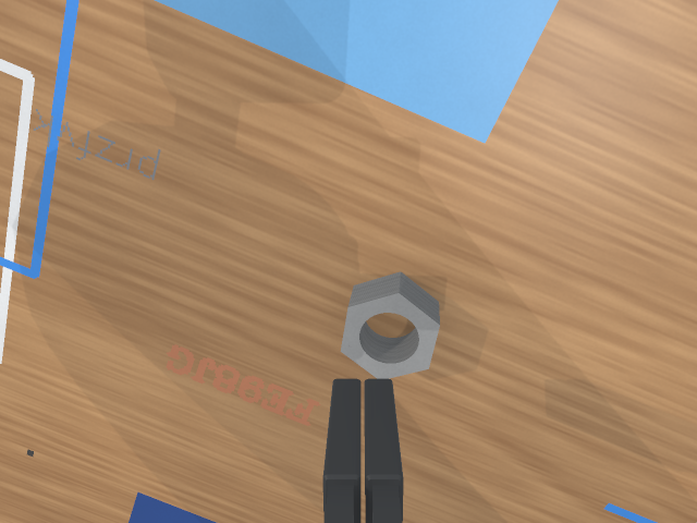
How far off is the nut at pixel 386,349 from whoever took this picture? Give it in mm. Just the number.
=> 161
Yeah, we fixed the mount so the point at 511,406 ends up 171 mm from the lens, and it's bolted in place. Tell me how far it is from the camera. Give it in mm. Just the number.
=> 171
